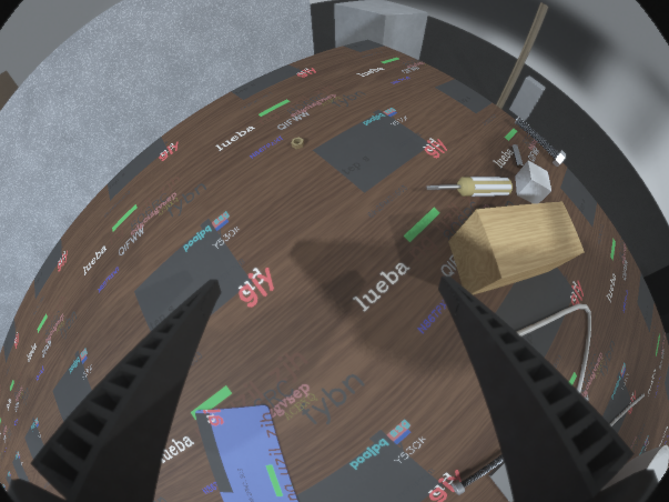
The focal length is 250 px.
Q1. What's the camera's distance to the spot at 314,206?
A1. 0.178 meters.

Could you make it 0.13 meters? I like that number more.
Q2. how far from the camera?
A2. 0.178 meters.

